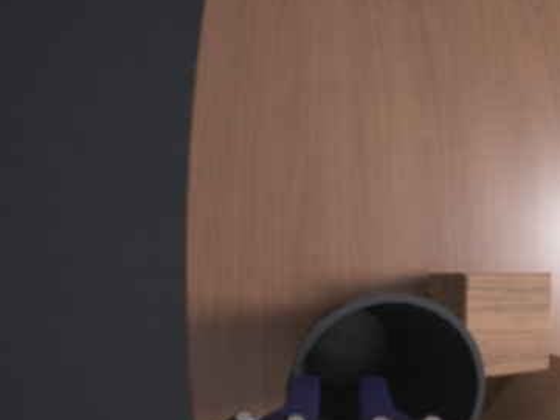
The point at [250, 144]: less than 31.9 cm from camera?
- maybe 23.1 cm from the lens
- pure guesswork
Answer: yes
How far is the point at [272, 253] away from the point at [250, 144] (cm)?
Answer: 6.7
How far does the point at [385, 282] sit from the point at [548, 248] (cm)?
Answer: 12
